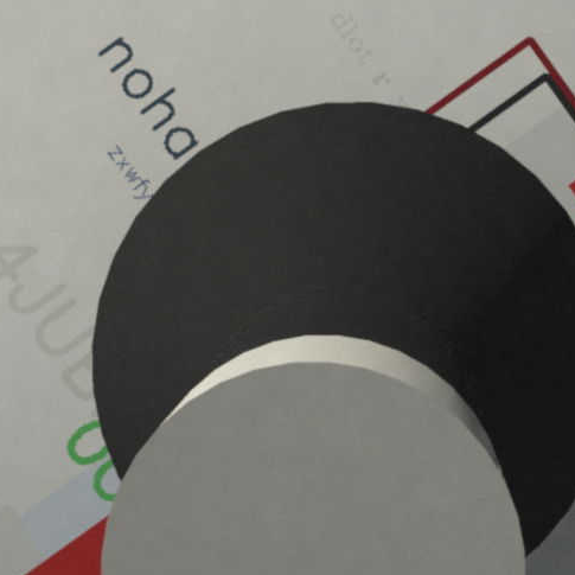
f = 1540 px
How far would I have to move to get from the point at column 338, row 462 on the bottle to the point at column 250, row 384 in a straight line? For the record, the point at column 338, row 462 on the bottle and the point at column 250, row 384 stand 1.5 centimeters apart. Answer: 1.5 centimeters.
